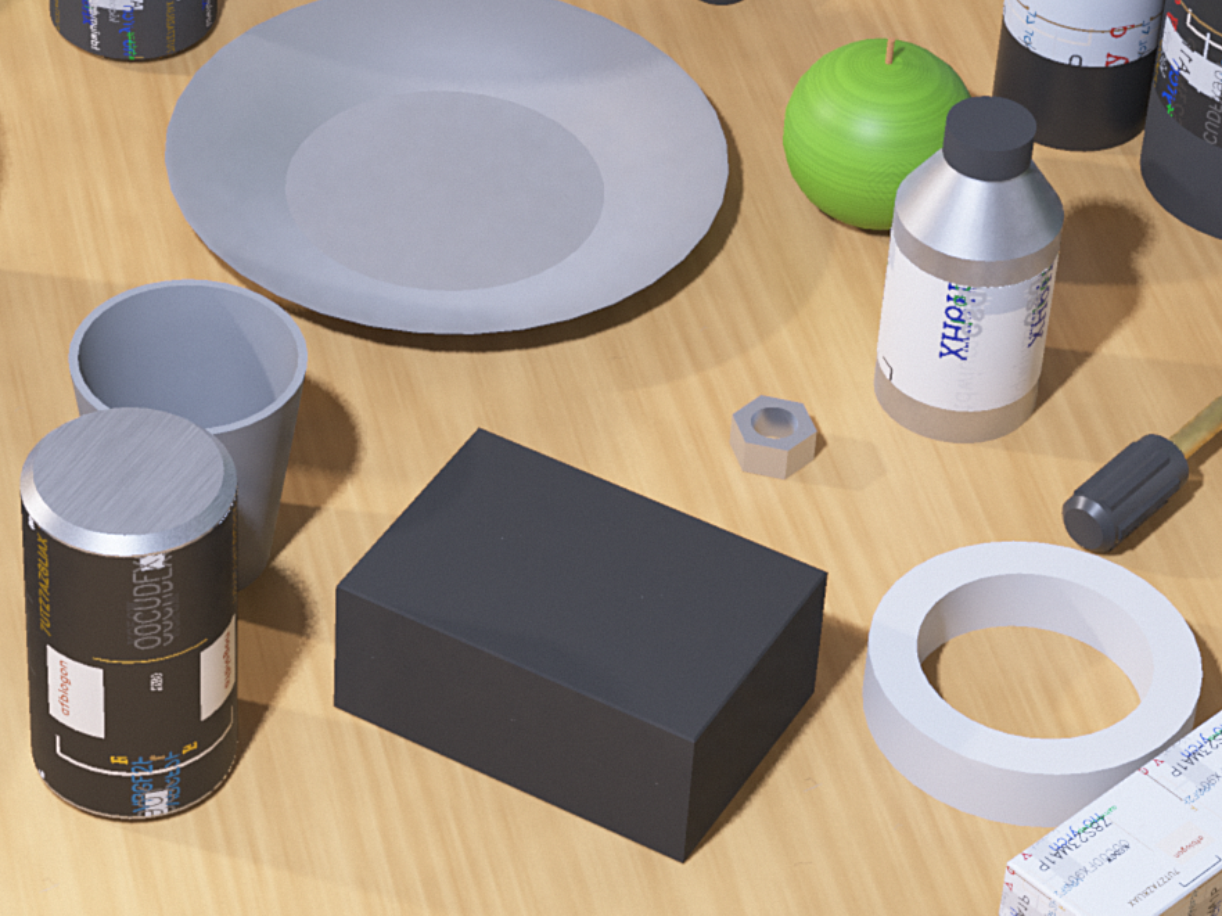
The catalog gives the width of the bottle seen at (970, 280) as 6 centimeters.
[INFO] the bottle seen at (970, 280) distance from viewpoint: 166 centimeters
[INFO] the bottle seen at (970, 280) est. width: 6 centimeters
